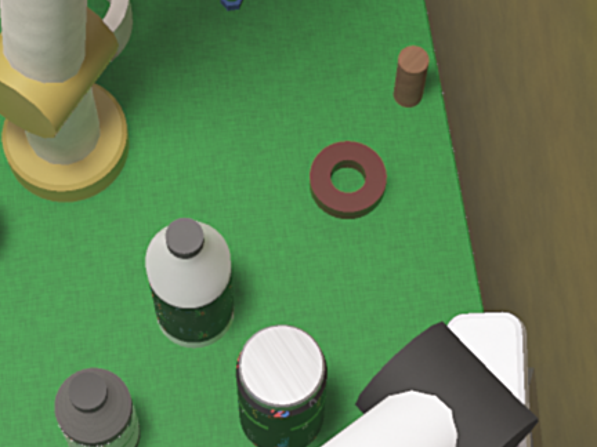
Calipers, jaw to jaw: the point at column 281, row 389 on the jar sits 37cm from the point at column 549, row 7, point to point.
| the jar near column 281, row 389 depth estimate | 103cm |
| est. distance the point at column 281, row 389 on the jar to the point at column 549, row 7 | 37cm |
